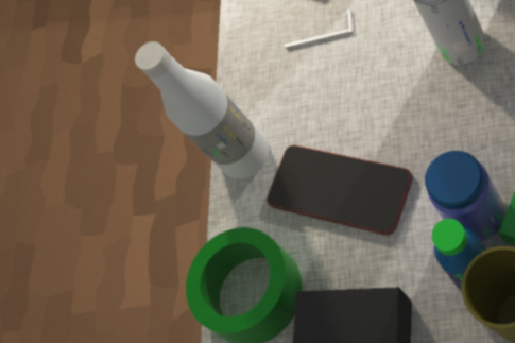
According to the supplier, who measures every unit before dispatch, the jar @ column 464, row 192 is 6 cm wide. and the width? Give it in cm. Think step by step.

True size: about 6.0 cm (from the question)
So the width is 6.0 cm.
